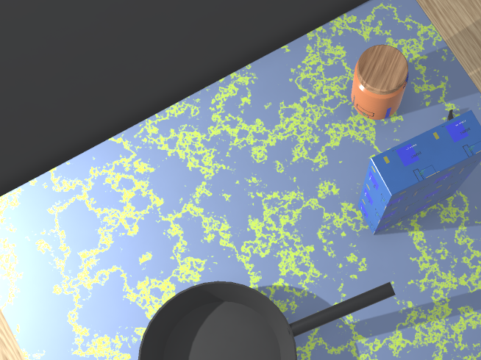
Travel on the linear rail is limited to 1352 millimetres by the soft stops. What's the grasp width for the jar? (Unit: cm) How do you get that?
Distance: about 87.9 cm
Endpoints: (353, 73), (404, 90)
Size in pixels = sqrt((404 - 353)^2 + (90 - 73)^2) = 54 px
Focal length: about 560 px
Real size = distance * size in pixels / focal length = 87.9 * 54 / 560 = 8.5 cm
